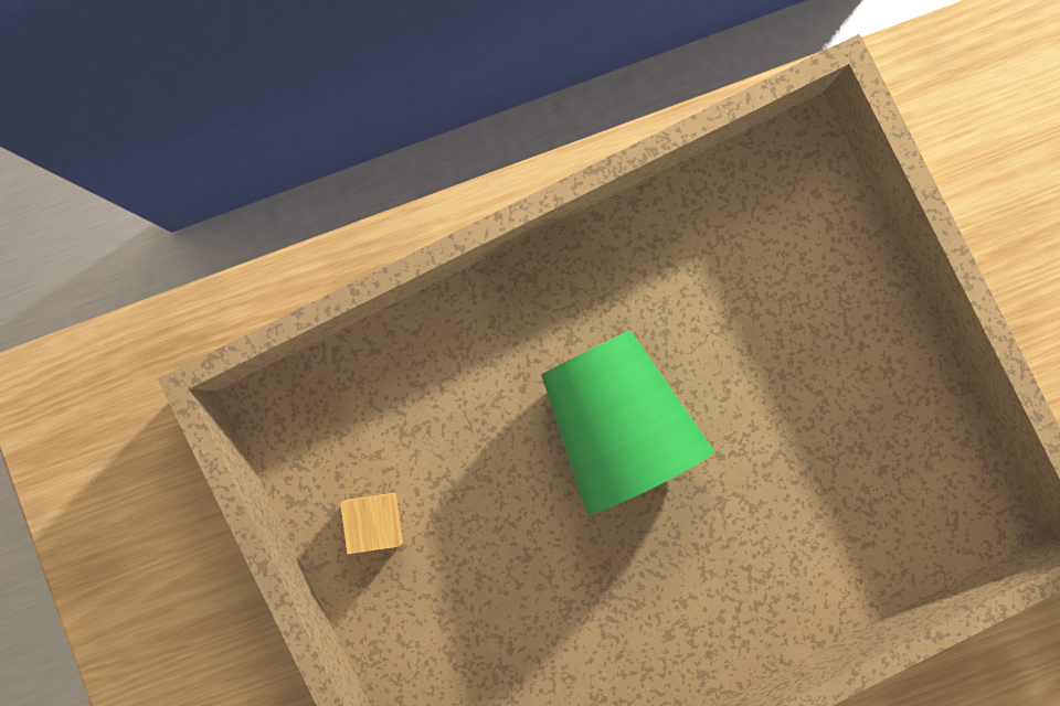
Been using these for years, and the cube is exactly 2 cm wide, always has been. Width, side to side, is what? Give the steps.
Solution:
Physical size ≈ 2.0 cm (as stated)
So the width is 2.0 cm.
